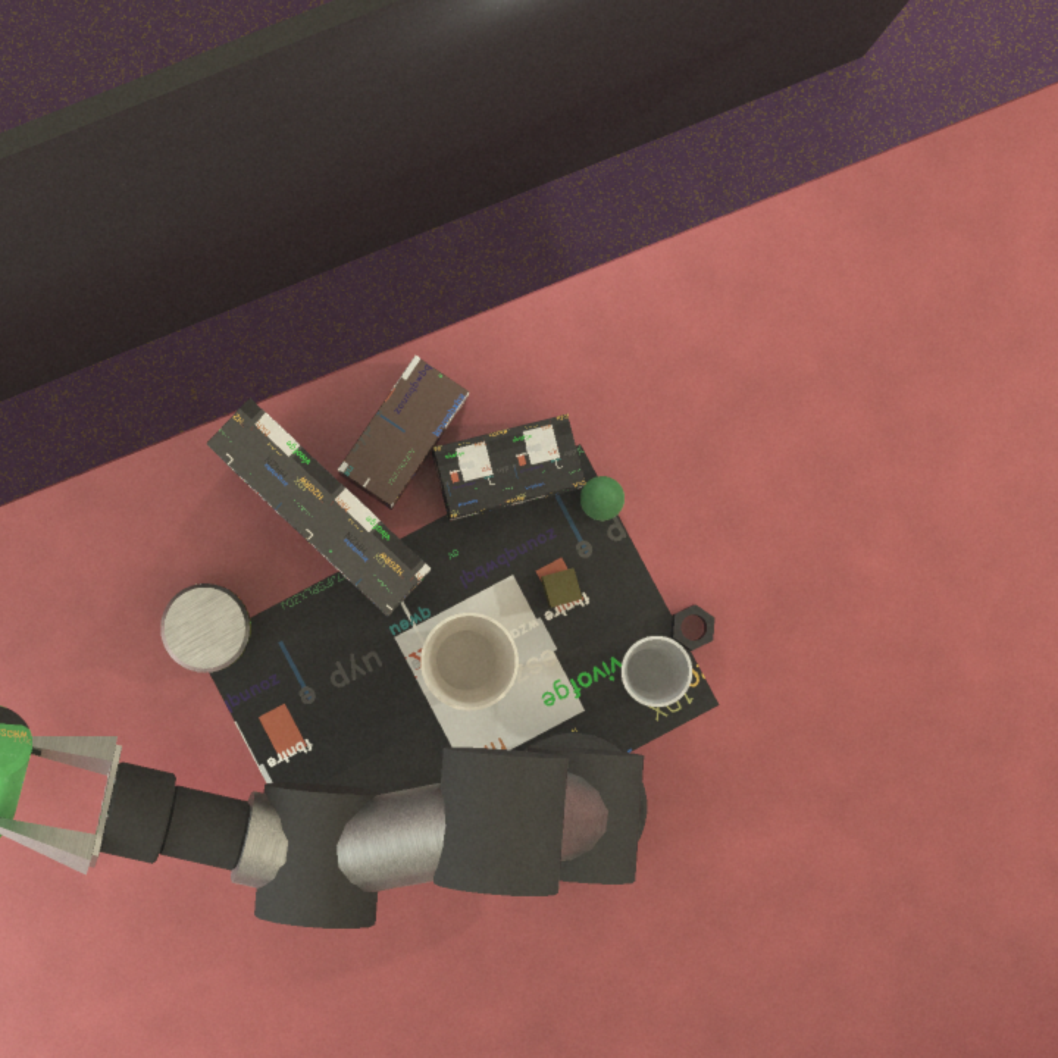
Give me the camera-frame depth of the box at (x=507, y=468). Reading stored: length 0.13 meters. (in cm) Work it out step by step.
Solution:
True size = 13.0 cm, as given
Edges: (439, 484), (576, 450)
Apparent size = sqrt((576 - 439)^2 + (484 - 450)^2) = 141 px
Focal length ≈ 2300 px
Distance from the camera = focal length * true size / apparent size = 2300 * 13.0 / 141 = 212.1 cm
